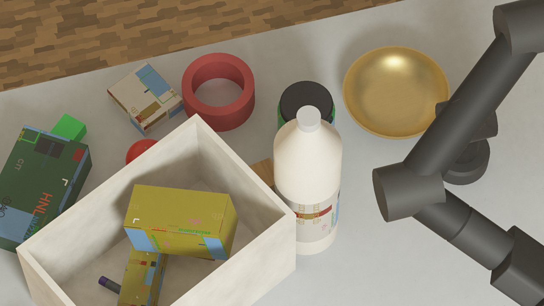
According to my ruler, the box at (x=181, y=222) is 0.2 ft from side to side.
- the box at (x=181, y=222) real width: 0.2 ft
